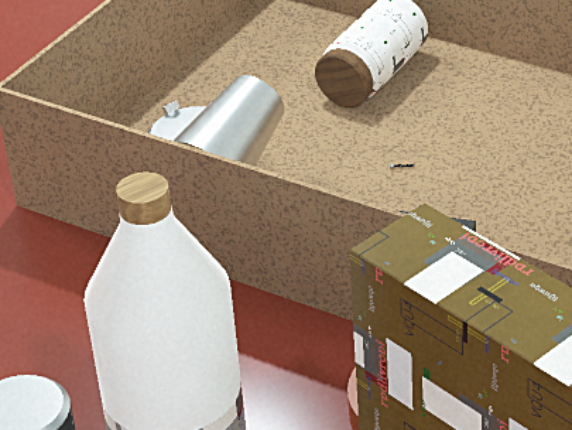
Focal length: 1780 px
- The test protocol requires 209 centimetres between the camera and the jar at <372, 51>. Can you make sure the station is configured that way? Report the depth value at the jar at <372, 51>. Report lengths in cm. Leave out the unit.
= 161
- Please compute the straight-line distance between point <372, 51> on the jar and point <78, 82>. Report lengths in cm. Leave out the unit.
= 26.4
